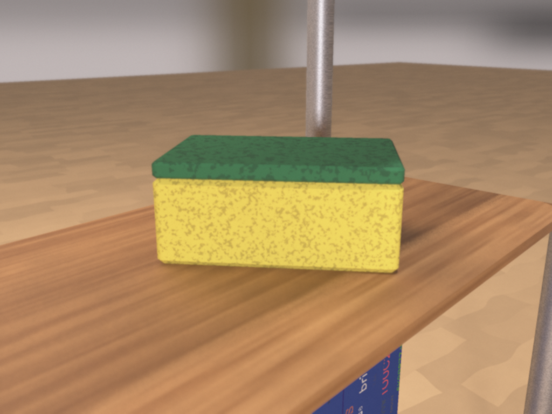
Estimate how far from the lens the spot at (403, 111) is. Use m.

2.428

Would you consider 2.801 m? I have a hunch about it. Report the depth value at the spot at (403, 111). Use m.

2.428

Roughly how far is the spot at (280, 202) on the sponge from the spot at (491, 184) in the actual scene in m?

1.188

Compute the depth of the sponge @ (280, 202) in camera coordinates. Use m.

0.205

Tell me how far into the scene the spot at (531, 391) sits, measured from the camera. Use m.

0.316

